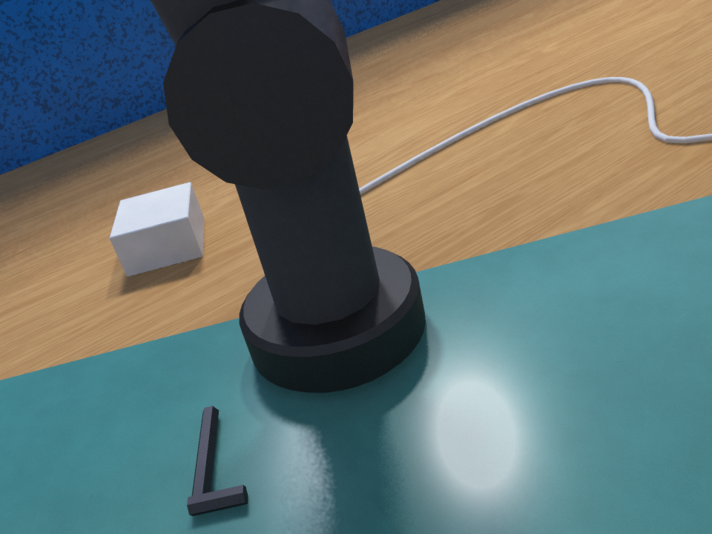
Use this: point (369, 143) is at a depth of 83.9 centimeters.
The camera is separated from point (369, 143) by 83.9 centimeters.
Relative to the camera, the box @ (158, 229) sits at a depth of 66.1 centimeters.
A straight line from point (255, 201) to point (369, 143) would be 42.7 centimeters long.
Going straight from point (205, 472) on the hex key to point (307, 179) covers 19 centimeters.
